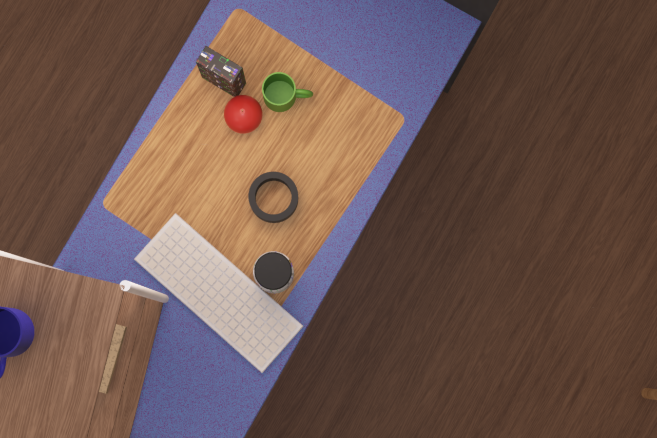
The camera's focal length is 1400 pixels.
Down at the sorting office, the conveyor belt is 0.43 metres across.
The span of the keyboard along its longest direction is 0.36 metres.
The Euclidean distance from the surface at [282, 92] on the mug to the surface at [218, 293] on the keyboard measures 0.45 metres.
